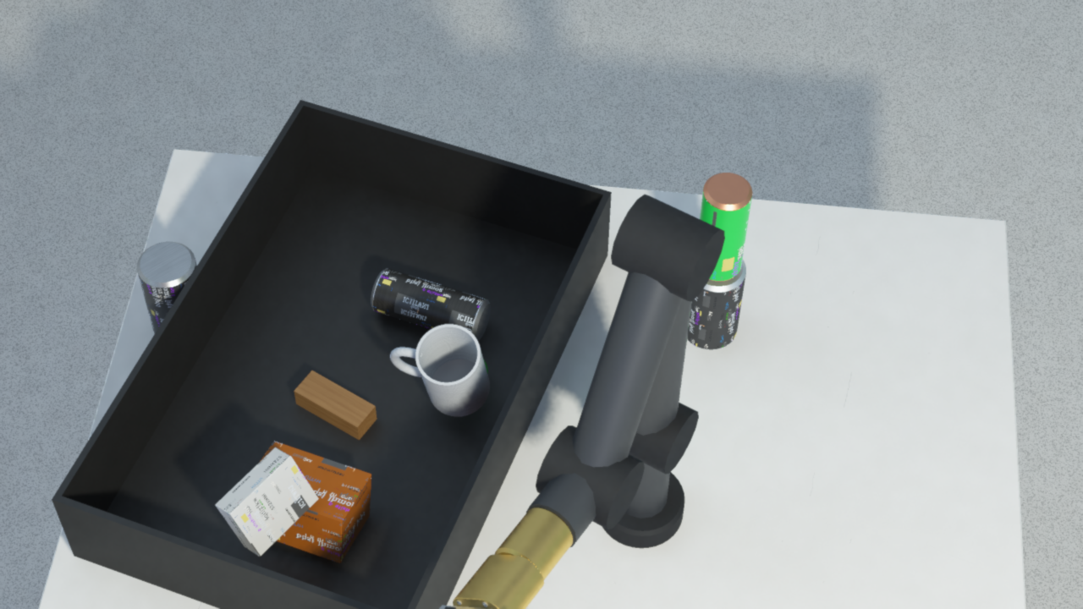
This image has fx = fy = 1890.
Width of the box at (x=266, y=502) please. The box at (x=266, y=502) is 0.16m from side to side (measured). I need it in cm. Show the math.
Real size = 16.0 cm, as given
There's nothing to calculate: the width is 16.0 cm.
